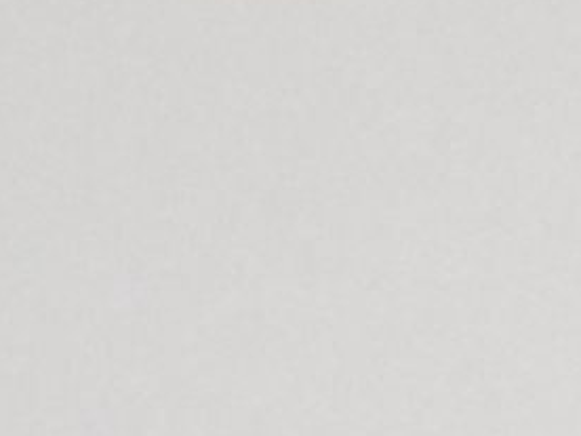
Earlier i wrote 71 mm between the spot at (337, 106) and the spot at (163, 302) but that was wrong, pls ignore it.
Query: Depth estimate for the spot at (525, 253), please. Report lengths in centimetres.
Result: ~81.9 cm.
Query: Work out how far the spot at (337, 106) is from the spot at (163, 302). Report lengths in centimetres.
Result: ~7 cm.
